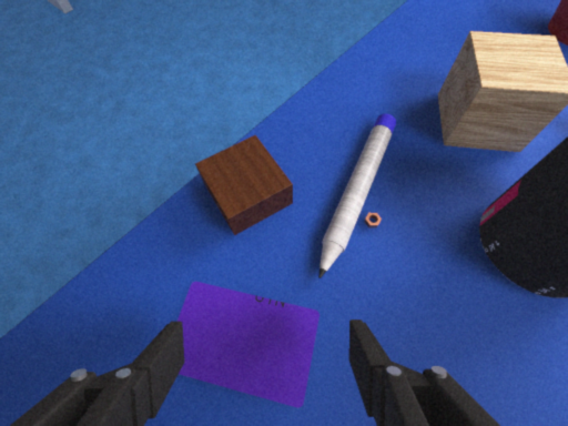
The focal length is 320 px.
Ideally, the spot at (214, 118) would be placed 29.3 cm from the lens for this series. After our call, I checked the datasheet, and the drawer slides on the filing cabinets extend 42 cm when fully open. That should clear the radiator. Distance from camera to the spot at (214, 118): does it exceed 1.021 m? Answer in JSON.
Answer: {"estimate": true}
